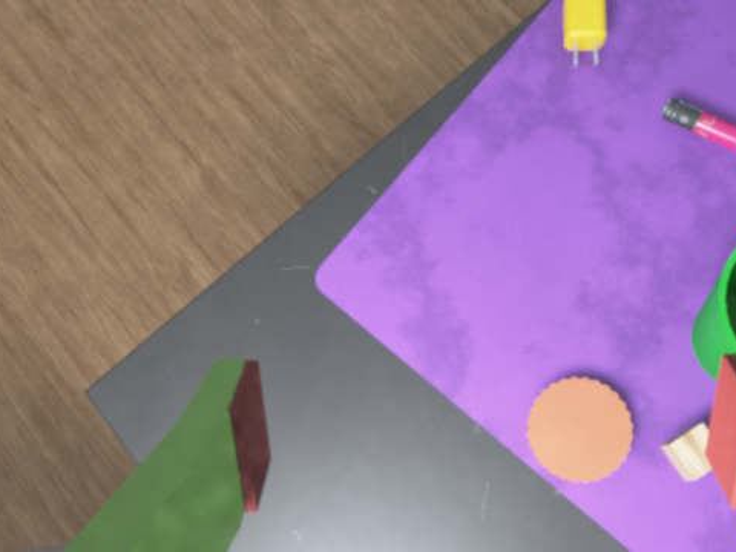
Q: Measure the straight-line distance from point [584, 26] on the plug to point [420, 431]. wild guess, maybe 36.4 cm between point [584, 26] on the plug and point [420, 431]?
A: Roughly 27 cm
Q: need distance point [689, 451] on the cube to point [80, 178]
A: Roughly 140.1 cm
